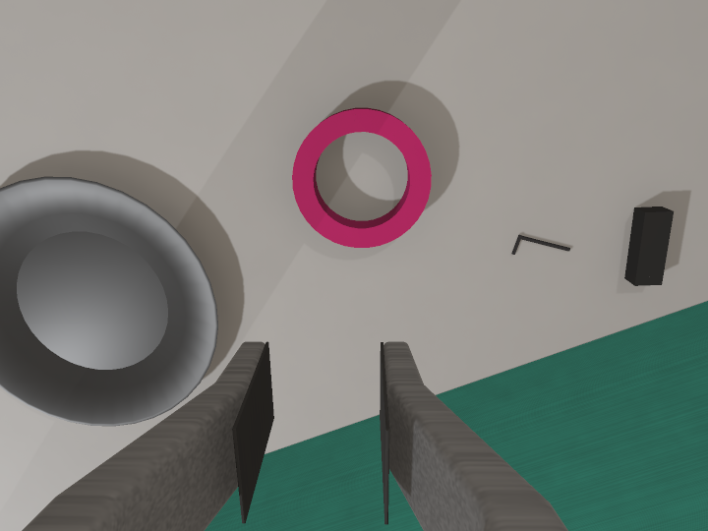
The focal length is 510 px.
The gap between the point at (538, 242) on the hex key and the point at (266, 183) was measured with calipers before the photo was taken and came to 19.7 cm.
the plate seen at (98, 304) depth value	38.5 cm.
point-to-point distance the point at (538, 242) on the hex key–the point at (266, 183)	19.7 cm.
